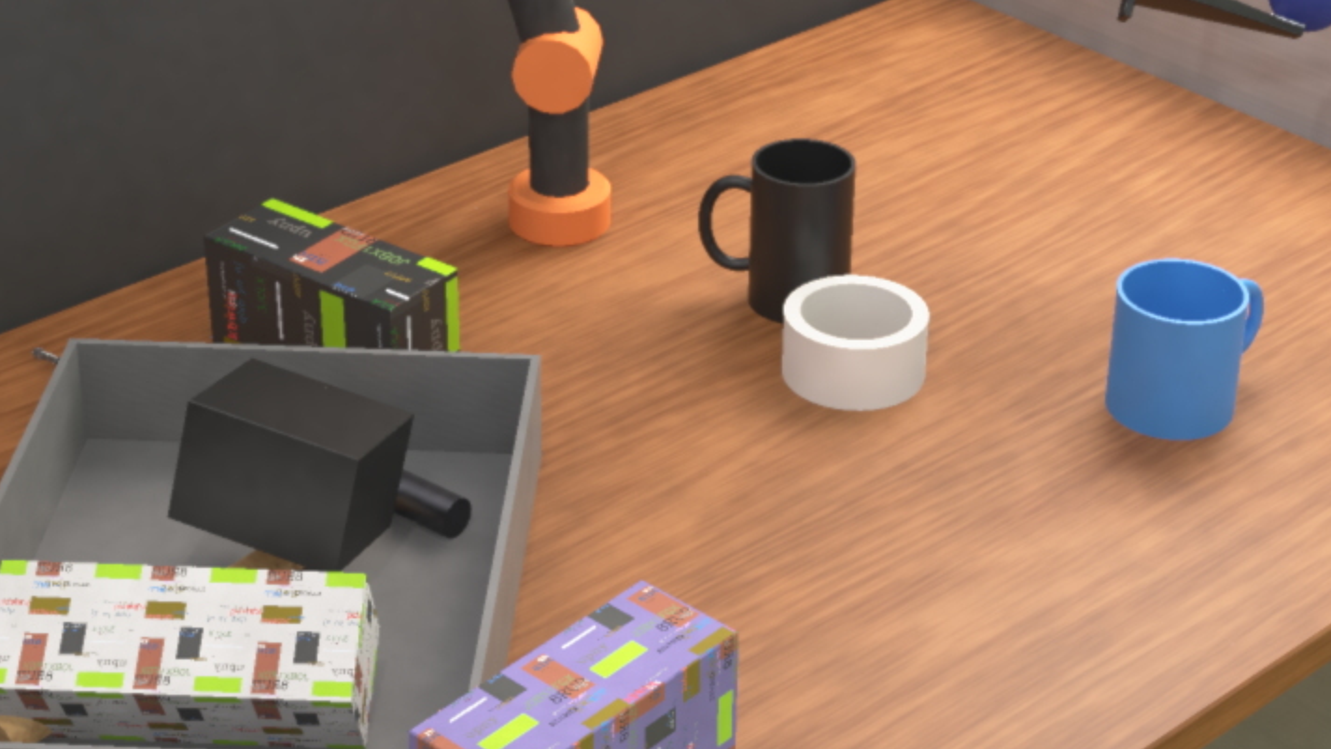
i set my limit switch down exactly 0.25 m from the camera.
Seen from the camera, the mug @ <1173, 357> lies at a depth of 1.72 m.
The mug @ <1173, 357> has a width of 0.08 m.
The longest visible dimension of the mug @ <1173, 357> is 0.12 m.
